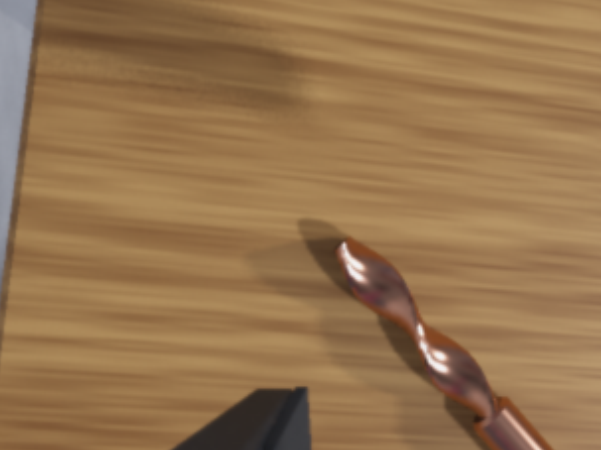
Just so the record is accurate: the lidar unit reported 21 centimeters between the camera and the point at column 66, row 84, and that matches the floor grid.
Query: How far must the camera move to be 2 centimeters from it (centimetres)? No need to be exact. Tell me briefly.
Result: It works out to 19 centimeters.
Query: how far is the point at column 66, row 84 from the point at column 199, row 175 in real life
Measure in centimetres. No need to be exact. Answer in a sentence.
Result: The Euclidean distance from the point at column 199, row 175 to the point at column 66, row 84 measures 3 centimeters.
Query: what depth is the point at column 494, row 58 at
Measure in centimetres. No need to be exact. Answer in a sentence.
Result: Along the camera's viewing axis, the point at column 494, row 58 is 21 centimeters out.
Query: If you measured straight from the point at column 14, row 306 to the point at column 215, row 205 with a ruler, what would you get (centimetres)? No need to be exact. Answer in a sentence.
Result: The point at column 14, row 306 and the point at column 215, row 205 are 4 centimeters apart.
